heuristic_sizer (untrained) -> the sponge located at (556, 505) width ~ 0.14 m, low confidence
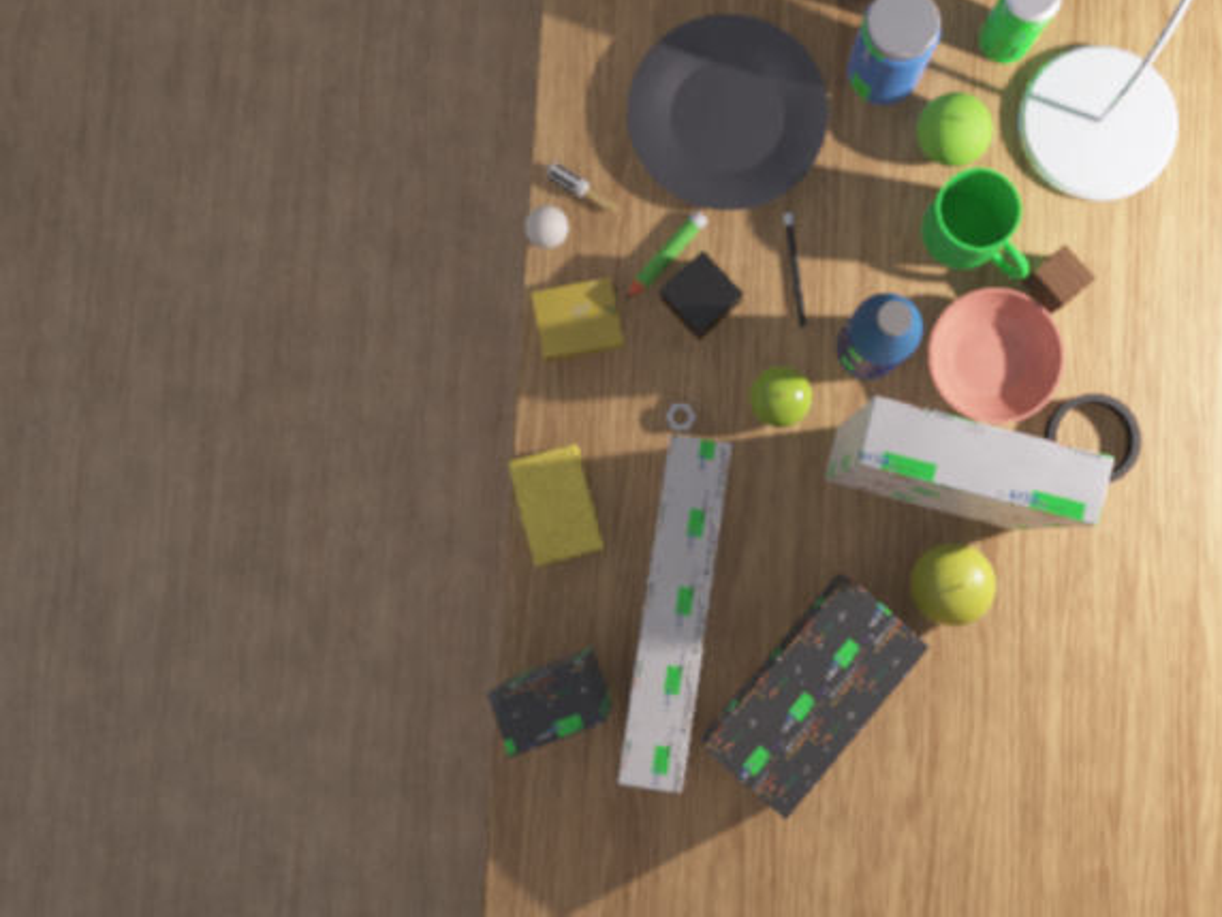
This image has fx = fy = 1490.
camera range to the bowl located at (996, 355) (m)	1.51
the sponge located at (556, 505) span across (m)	0.07
